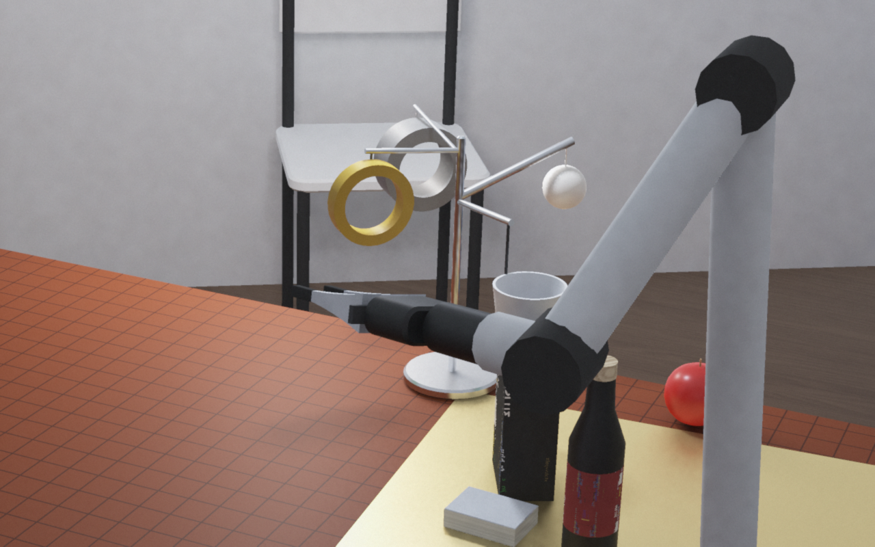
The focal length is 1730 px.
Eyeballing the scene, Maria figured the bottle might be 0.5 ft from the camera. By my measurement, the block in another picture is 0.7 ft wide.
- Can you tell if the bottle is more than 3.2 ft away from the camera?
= Yes.
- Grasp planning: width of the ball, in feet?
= 0.2
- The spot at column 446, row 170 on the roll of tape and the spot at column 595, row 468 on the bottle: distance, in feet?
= 2.1
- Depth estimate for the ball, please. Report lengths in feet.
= 7.2
